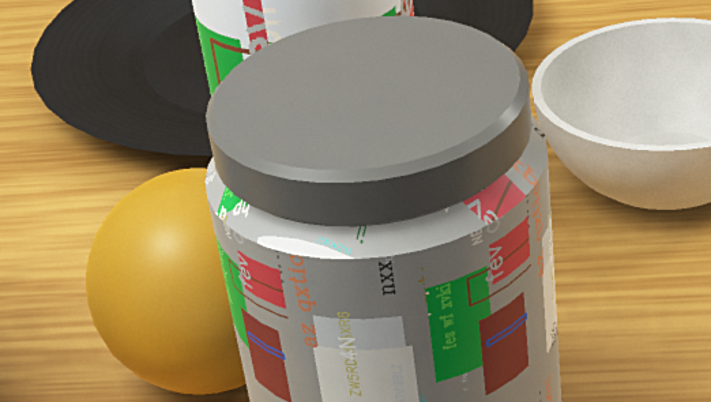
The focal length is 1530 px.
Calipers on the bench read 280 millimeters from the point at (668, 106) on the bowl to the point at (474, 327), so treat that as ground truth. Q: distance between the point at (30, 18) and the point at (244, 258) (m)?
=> 0.481
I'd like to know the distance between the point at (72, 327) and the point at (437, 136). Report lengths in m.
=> 0.256
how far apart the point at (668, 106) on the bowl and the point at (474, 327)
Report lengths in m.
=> 0.28
